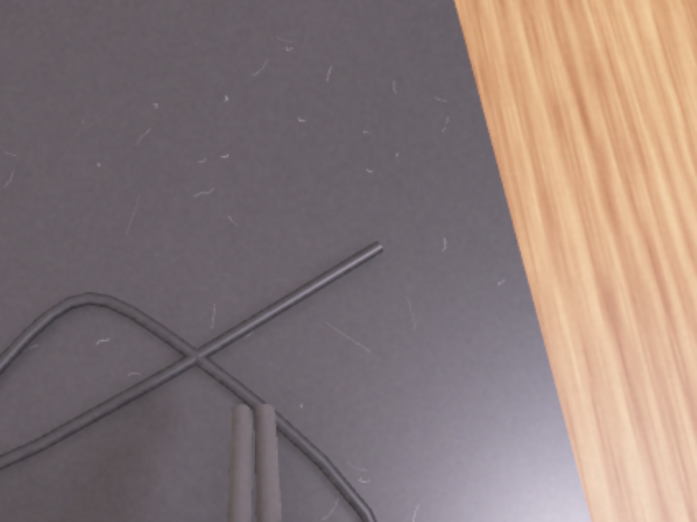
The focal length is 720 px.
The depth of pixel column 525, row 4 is 286mm.
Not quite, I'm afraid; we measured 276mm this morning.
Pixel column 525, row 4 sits 276mm from the camera.
